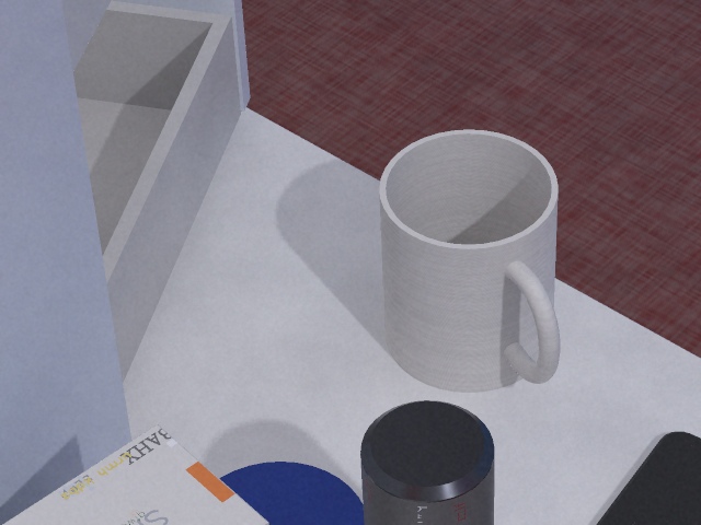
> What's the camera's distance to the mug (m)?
1.03 m.
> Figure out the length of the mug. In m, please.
Looks like 0.127 m.
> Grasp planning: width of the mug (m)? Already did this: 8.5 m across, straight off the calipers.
It looks closer to 0.081 m, so I'd double-check that 8.5 m.
